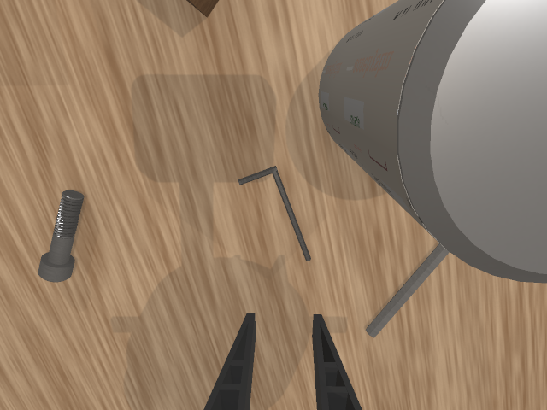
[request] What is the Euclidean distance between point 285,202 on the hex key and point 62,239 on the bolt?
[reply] Looks like 4.4 in.
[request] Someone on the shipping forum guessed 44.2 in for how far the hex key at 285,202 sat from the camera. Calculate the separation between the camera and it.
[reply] It's about 7.6 in away.
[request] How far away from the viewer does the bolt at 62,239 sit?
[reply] Its depth is about 7.4 in.
